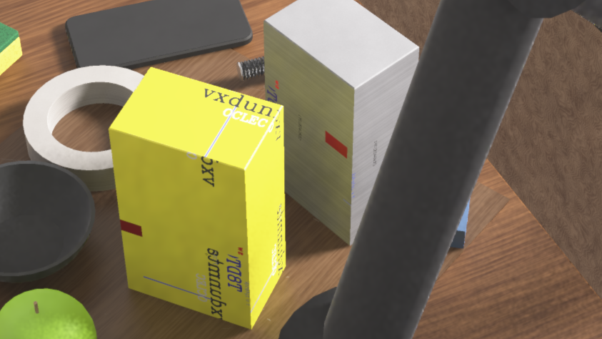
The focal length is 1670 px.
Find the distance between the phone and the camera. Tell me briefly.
54.4 inches.
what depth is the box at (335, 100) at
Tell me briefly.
About 44.8 inches.
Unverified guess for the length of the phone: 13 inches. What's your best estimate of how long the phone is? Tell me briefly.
Somewhere around 5.8 inches.
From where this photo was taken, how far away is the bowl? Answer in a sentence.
It's about 49.2 inches away.
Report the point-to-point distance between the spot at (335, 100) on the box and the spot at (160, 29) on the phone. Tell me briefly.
Around 11.3 inches, point to point.
